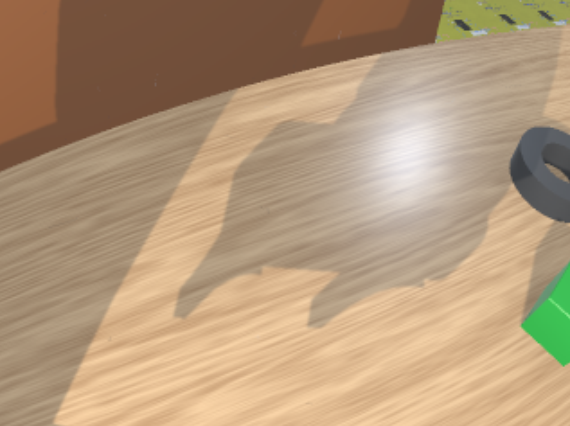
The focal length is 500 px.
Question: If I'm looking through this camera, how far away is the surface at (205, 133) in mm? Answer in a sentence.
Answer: The camera is separated from the surface at (205, 133) by 300 mm.

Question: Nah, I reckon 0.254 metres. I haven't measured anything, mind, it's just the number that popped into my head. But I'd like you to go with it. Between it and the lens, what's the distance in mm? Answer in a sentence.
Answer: Relative to the camera, the surface at (205, 133) sits at a depth of 300 mm.

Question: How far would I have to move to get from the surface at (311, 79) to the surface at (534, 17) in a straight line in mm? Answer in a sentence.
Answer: From the surface at (311, 79) to the surface at (534, 17) it is 2362 mm.

